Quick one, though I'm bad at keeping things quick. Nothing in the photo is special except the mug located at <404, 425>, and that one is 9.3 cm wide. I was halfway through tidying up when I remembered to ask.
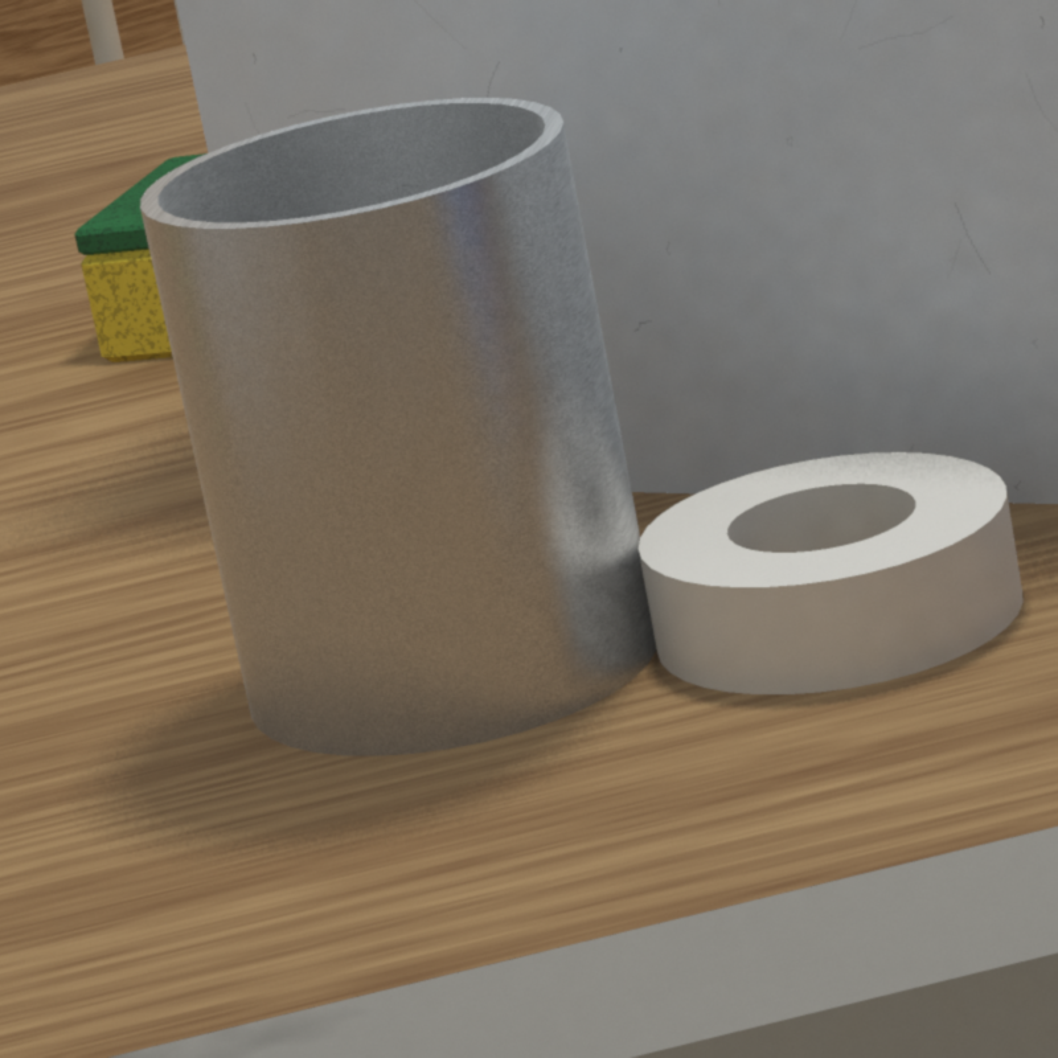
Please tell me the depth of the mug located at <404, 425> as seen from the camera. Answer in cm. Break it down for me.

Physical size ~ 9.3 cm (your figure)
Edges: (198, 470), (612, 388)
Apparent size = sqrt((612 - 198)**2 + (470 - 388)**2) = 422 px
Focal length ~ 4300 px
Depth = focal length * physical size / apparent size = 4300 * 9.3 / 422 = 94.8 cm
